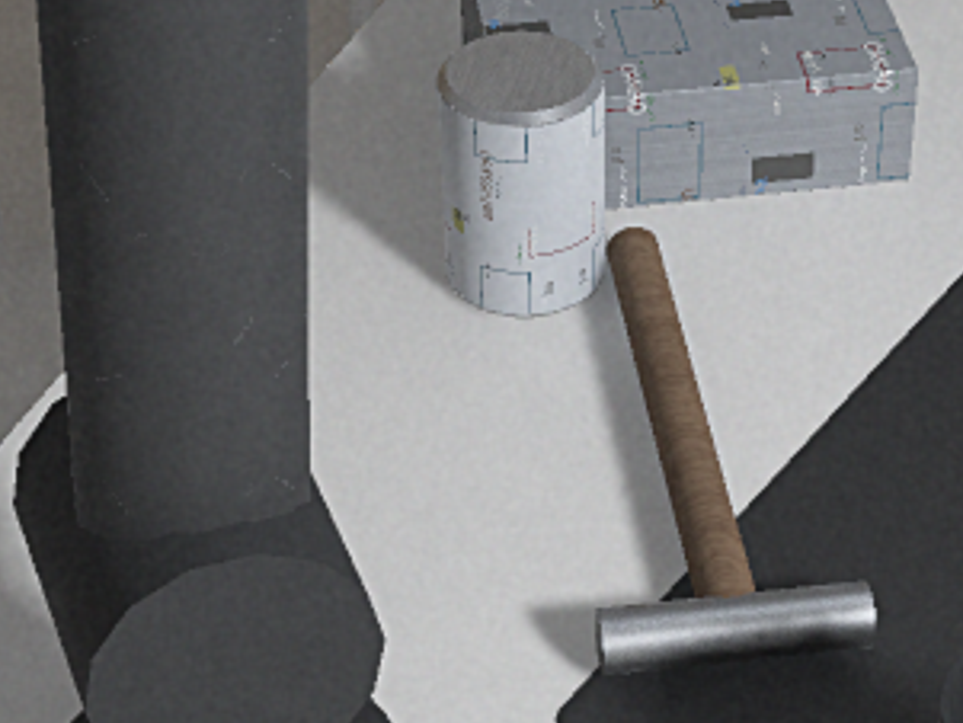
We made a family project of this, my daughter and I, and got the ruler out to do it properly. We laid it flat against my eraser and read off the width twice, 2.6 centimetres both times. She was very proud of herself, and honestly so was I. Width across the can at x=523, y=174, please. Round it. Roughly 7 centimetres.
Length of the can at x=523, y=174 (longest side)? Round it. Roughly 12 centimetres.
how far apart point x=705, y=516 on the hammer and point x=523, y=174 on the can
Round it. Roughly 19 centimetres.
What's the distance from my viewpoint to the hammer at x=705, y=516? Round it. Roughly 117 centimetres.
